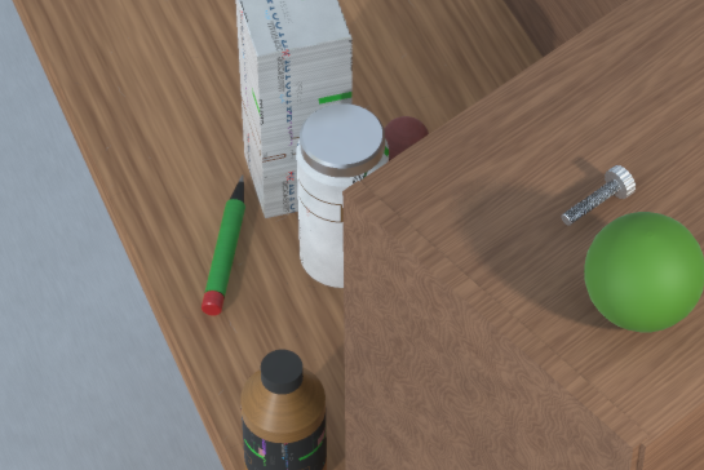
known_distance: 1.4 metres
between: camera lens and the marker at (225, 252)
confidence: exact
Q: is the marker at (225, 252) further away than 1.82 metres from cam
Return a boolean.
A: false
